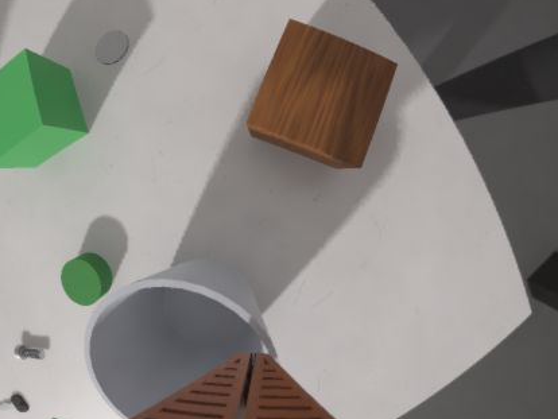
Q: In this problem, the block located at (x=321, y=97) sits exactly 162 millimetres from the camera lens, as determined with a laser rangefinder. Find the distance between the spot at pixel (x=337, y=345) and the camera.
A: 246 millimetres
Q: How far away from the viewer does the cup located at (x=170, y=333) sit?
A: 228 millimetres
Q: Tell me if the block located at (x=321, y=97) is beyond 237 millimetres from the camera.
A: no
